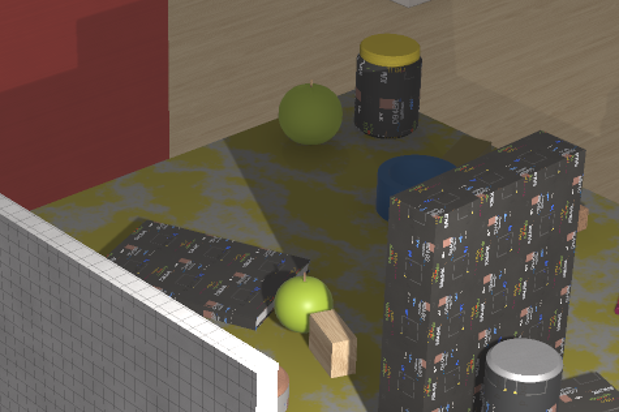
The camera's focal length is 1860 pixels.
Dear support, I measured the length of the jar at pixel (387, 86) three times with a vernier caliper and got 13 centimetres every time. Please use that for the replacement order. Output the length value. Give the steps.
Physical size ~ 13.0 cm (from the question)
No estimate is needed, so the answer is 13.0 cm.
